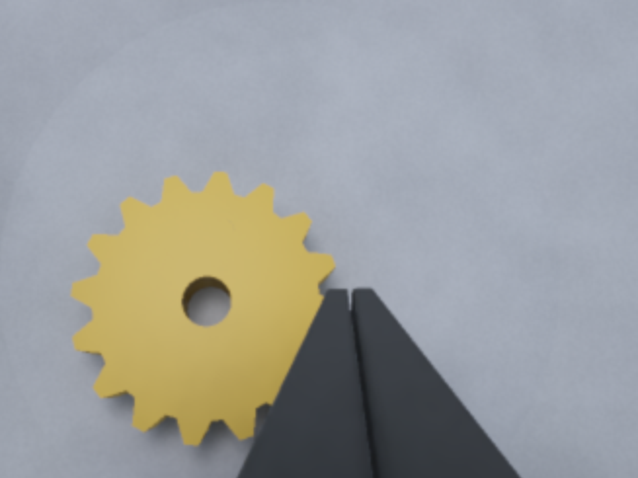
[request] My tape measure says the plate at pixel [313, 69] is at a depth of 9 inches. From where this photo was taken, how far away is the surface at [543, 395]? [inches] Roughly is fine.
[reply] Depth: 9 inches.
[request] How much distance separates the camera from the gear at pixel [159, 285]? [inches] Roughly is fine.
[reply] Depth: 7 inches.
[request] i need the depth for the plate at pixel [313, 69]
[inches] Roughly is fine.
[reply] 9 inches.
